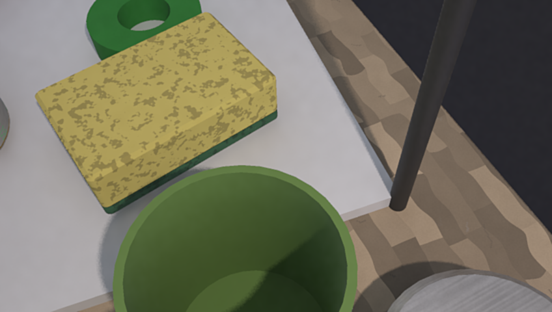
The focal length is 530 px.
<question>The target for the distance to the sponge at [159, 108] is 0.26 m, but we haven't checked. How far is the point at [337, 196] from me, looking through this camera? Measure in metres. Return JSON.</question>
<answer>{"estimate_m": 0.26}</answer>
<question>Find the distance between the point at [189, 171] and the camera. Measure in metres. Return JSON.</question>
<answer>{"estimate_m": 0.271}</answer>
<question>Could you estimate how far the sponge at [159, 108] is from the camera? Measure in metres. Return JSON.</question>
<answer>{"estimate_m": 0.254}</answer>
